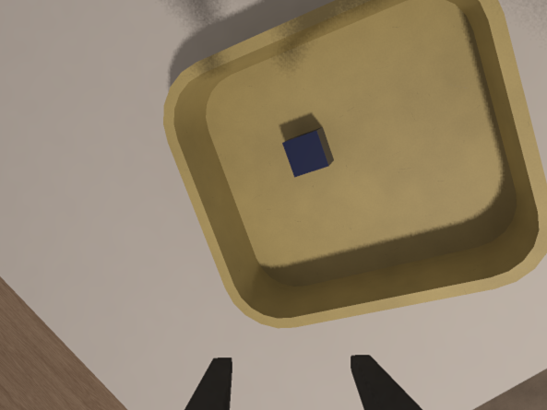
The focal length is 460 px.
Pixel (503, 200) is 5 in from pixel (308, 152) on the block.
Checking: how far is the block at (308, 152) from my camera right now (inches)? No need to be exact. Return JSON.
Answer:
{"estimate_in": 11}
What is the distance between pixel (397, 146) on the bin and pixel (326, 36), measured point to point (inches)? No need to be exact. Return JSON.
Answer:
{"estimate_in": 3}
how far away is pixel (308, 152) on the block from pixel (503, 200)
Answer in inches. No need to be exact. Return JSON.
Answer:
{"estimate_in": 5}
